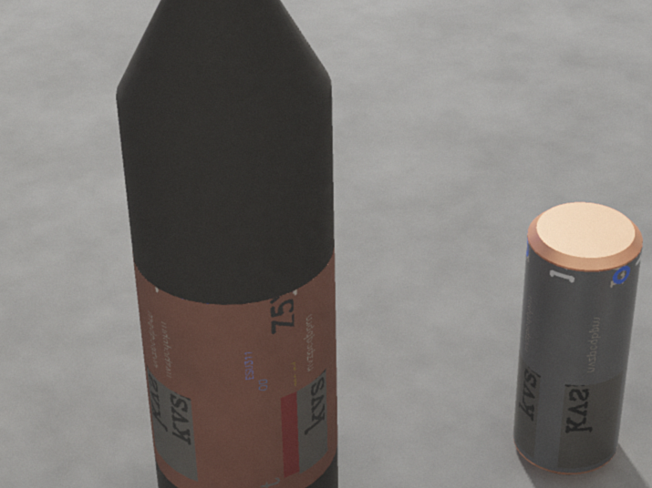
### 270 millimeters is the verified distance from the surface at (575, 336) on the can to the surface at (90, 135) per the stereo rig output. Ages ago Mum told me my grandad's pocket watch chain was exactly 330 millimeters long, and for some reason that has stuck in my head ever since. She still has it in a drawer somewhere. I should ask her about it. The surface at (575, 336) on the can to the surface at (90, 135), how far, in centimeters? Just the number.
27

